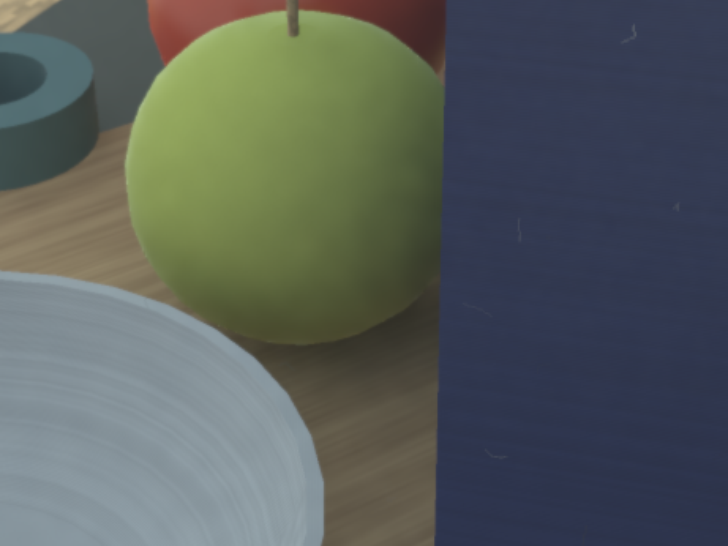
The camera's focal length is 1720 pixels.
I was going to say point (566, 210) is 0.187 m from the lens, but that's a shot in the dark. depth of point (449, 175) About 0.223 m
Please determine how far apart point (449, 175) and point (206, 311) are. About 0.165 m
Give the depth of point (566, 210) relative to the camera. About 0.222 m
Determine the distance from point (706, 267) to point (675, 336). About 0.012 m
